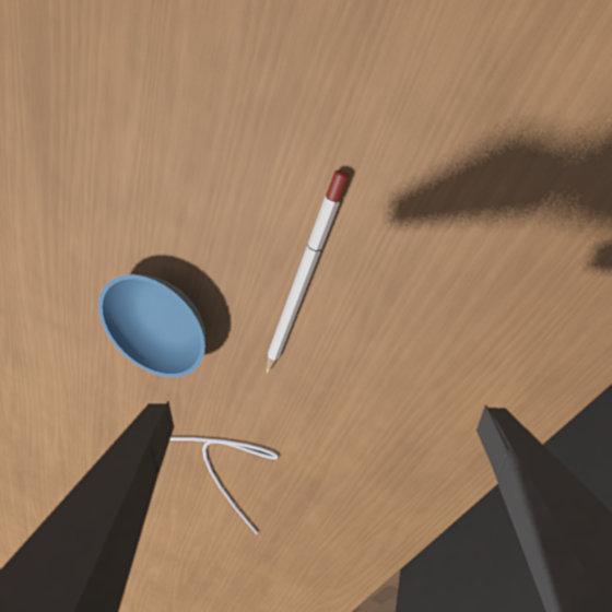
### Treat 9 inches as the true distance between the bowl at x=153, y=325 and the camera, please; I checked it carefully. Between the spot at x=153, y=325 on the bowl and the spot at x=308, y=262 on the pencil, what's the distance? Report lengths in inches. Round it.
approx. 4 inches

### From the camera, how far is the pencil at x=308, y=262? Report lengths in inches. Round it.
approx. 7 inches

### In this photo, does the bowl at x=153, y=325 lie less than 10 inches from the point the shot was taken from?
yes

